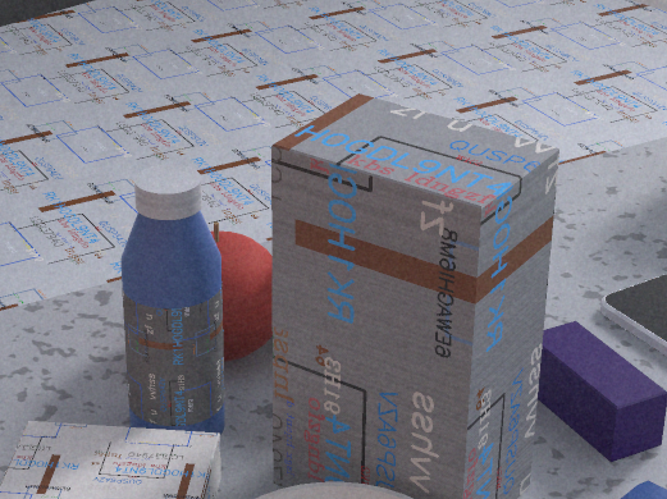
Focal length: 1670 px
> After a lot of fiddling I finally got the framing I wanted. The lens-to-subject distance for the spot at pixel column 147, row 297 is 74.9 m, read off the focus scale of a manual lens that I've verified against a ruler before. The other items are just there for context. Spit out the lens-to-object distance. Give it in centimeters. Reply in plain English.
That 74.9 m doesn't fit this picture. I'd estimate 74.9 centimetres.
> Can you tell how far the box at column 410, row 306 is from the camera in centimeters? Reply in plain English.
It's about 67.7 centimetres away.
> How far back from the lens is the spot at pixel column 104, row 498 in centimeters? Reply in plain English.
That's 71.2 centimetres.
